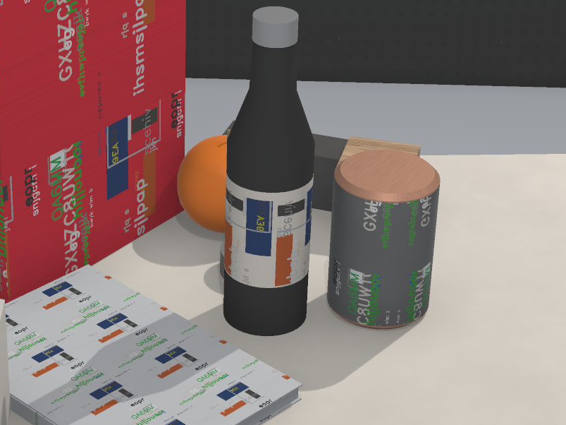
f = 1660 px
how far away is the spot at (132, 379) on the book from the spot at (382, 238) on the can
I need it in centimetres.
19.8 cm

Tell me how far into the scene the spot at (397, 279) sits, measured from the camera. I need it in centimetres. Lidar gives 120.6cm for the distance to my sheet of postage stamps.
The depth is 116.3 cm.

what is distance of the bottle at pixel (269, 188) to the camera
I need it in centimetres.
The depth is 111.6 cm.

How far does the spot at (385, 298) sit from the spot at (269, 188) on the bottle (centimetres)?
They're about 12.4 cm apart.

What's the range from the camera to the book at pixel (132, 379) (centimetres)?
I'd say 110 cm.

